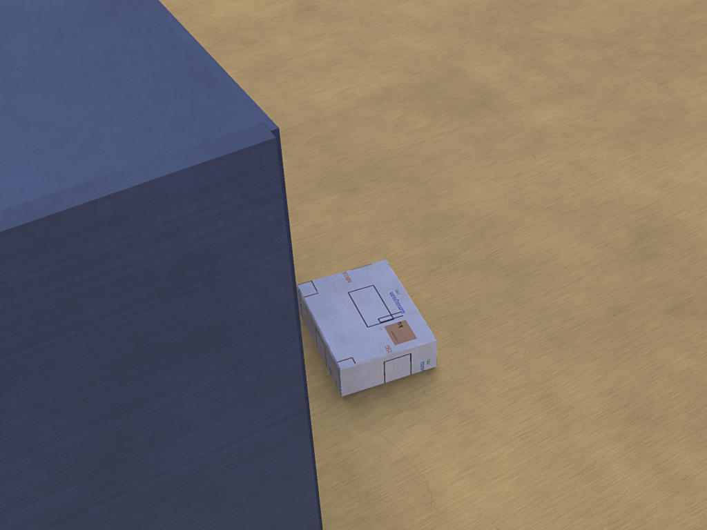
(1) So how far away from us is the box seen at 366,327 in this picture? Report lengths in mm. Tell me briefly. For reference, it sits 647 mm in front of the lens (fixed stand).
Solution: No need to estimate: it's 647 mm.
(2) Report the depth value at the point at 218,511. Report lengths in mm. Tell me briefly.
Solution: Depth: 490 mm.
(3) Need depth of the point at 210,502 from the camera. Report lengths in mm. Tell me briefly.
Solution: It's 482 mm away.
